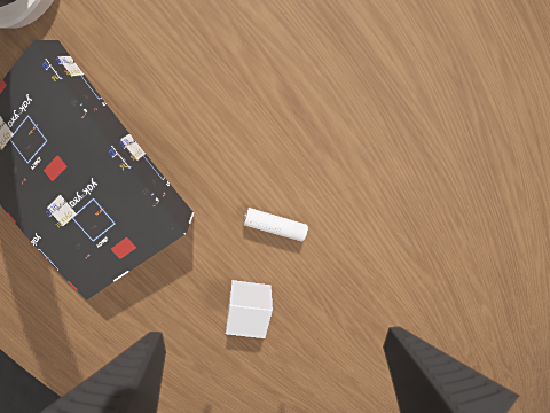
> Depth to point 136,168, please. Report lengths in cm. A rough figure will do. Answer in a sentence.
Point 136,168 sits about 22 centimeters away.
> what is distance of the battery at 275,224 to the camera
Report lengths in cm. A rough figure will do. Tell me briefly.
Roughly 26 centimeters from the viewpoint.
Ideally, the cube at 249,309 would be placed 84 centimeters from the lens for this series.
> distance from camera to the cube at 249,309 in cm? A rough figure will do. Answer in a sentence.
The camera is 27 centimeters from the cube at 249,309.
